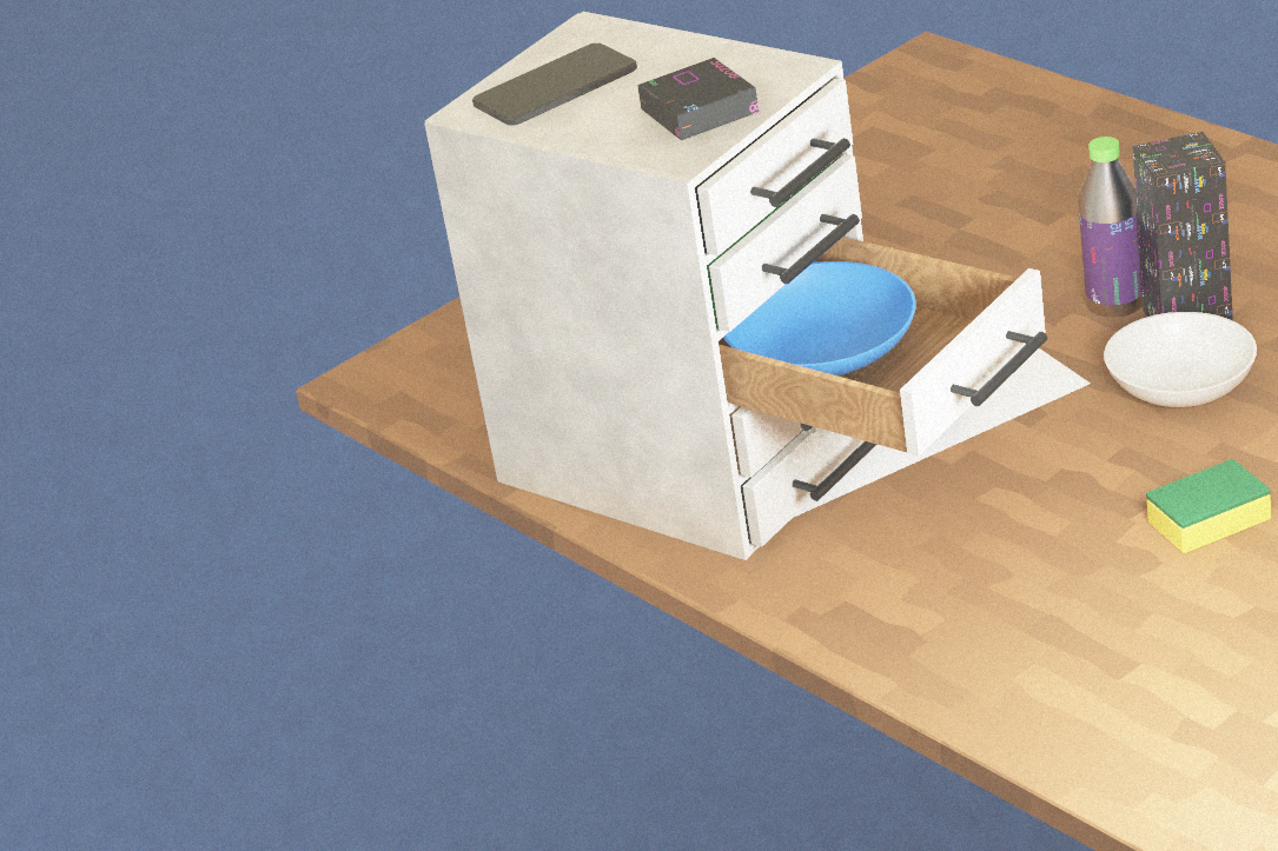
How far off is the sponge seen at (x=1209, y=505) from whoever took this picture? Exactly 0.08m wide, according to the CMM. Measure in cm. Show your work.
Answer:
Physical size = 8.0 cm (from the question)
Edges: (1196, 473), (1222, 538)
Size in pixels = sqrt((1222 - 1196)^2 + (538 - 473)^2) = 70 px
Focal length: about 2960 px
Distance from the camera = focal length * physical size / size in pixels = 2960 * 8.0 / 70 = 338.3 cm
